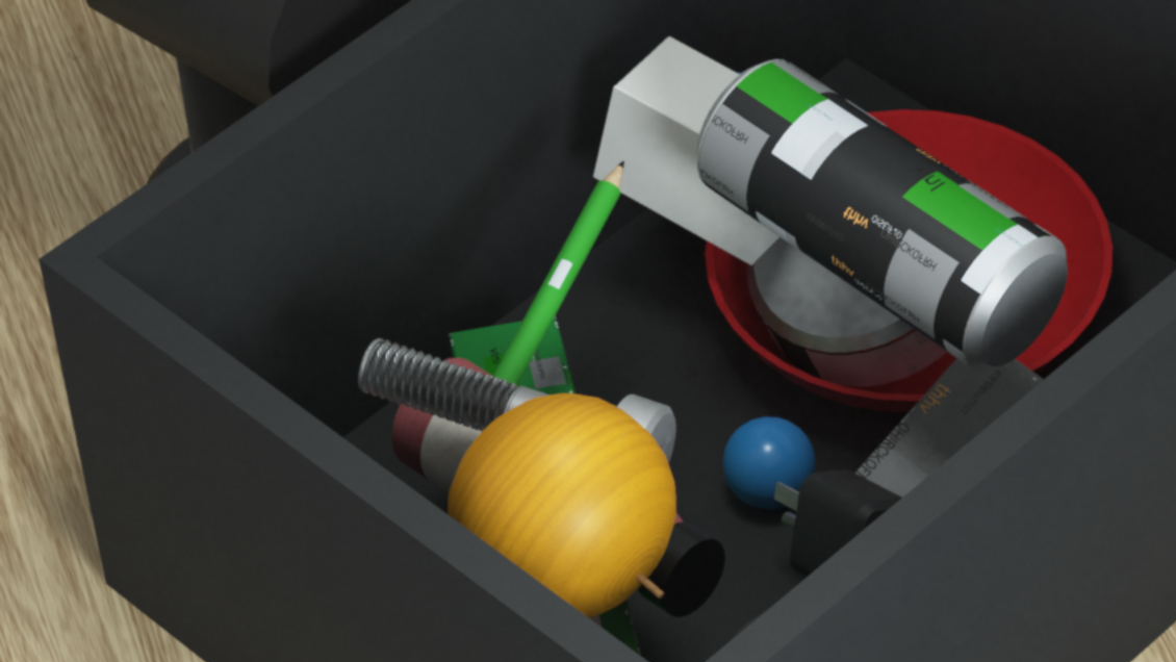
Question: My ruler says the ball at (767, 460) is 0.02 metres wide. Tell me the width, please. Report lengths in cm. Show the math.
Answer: Physical size = 2.0 cm (given)
Answer: 2.0 cm
